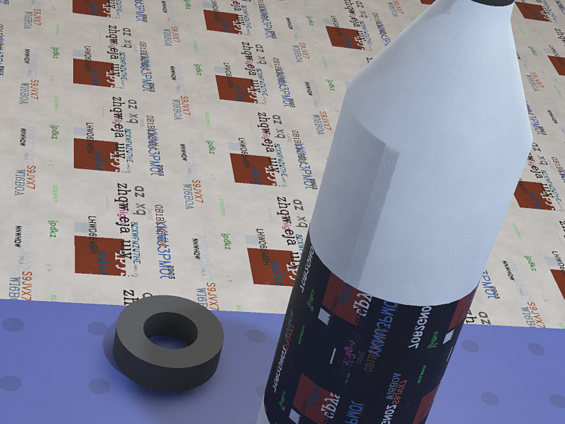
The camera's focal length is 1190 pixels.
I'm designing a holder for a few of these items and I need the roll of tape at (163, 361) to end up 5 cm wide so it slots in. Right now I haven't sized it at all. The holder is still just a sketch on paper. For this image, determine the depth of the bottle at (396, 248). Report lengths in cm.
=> The camera is separated from the bottle at (396, 248) by 53 cm.
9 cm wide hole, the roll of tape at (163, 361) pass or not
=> yep
